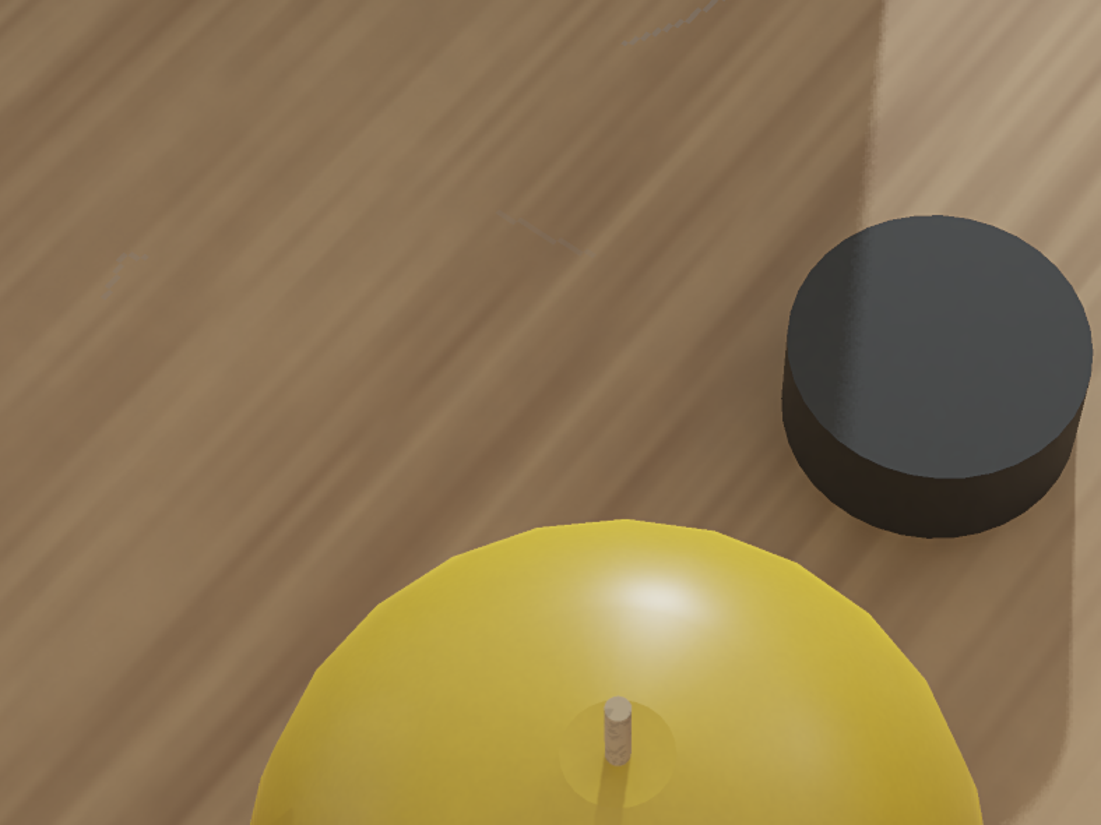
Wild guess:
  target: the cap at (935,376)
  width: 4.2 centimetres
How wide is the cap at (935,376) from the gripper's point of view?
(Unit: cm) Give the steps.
Distance from the camera: about 39.0 cm
Edges: (785, 356), (1084, 396)
Span in the image = sqrt((1084 - 785)^2 + (396 - 356)^2) = 302 px
Focal length: about 3210 px
True span = distance from the camera * span in the image / focal length = 39.0 * 302 / 3210 = 3.7 cm
